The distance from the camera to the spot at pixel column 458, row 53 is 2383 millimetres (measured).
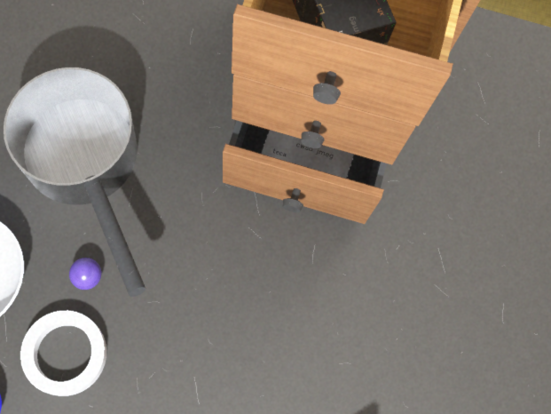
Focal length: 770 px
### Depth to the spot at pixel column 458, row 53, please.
Using the given value, 2383 millimetres.

